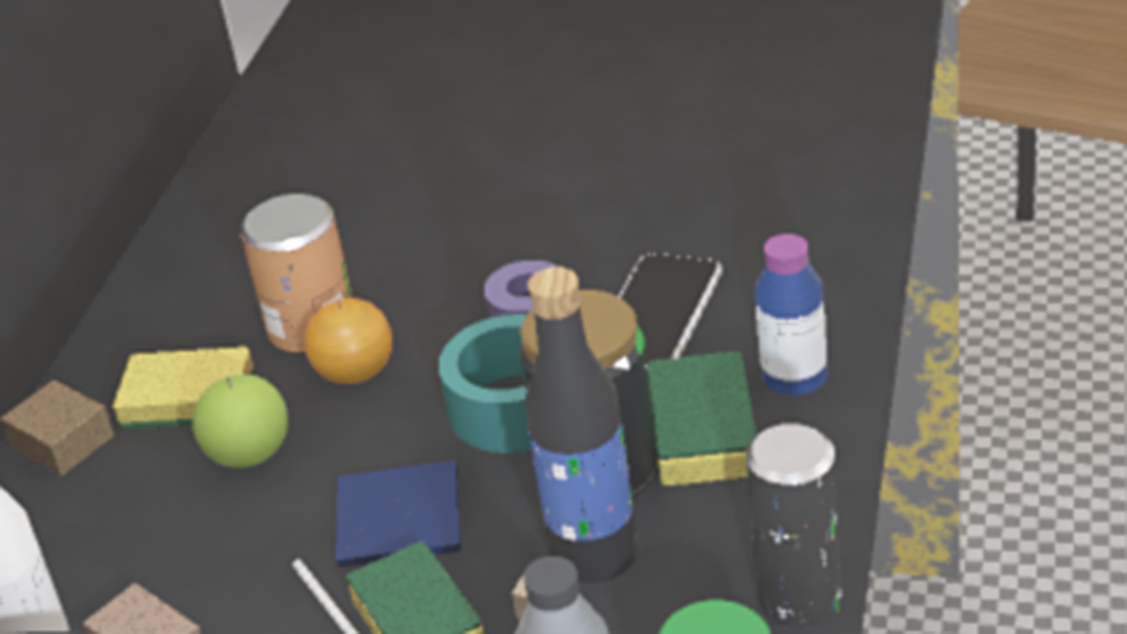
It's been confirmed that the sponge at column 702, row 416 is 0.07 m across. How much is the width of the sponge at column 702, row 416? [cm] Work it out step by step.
Physical size = 7.0 cm, as given
No estimate is needed, so the answer is 7.0 cm.
